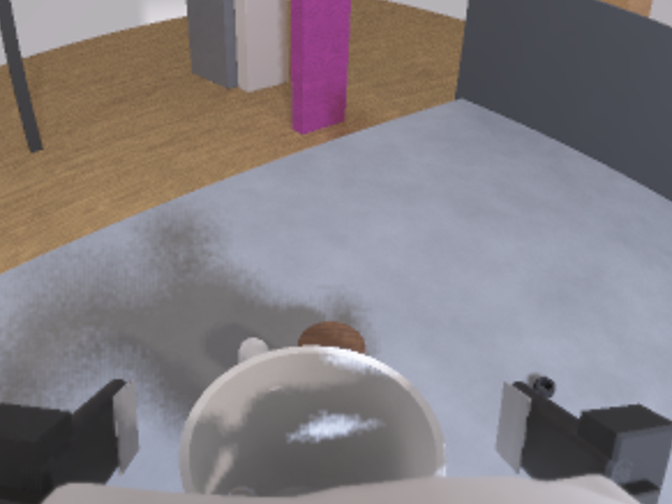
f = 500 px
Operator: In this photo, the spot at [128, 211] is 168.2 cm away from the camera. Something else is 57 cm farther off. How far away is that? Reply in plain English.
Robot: That comes to 225.2 cm.
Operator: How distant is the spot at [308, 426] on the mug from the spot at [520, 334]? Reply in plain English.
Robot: Between the spot at [308, 426] on the mug and the spot at [520, 334], the distance is 19.4 cm.
